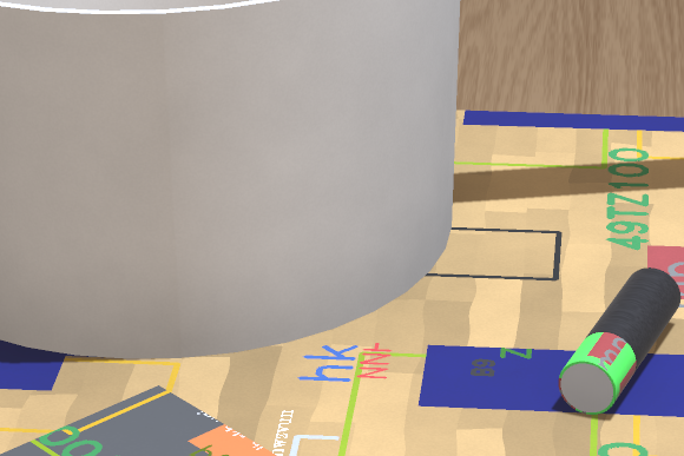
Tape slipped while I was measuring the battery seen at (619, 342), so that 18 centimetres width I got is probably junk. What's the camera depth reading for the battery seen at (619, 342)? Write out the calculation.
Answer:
True size ≈ 1.8 cm
Endpoints: (595, 323), (643, 357)
Apparent size = √((643 - 595)² + (357 - 323)²) = 59 px
Focal length ≈ 2460 px
Depth = focal length × true size / apparent size = 2460 × 1.8 / 59 = 75.1 cm
